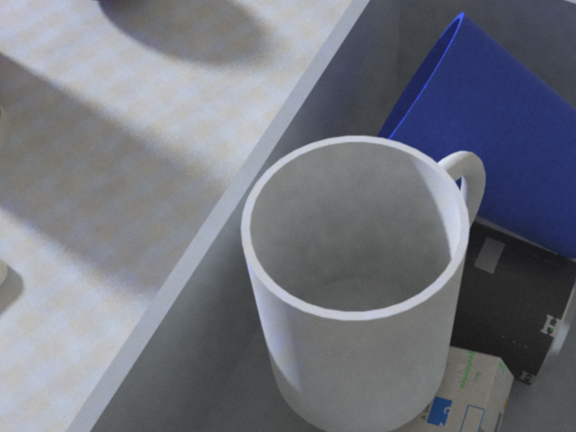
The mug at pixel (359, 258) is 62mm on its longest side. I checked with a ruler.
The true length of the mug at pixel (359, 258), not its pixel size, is 62mm.
